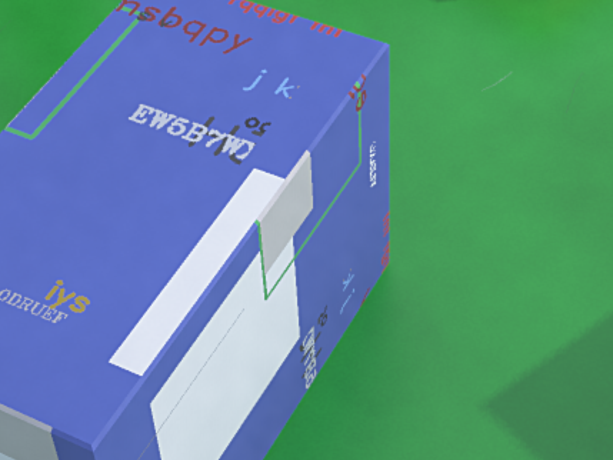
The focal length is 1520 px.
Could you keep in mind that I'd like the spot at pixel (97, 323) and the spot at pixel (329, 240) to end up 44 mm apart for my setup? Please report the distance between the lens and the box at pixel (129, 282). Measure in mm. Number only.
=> 306
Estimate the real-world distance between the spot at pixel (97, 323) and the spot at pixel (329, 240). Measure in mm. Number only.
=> 78
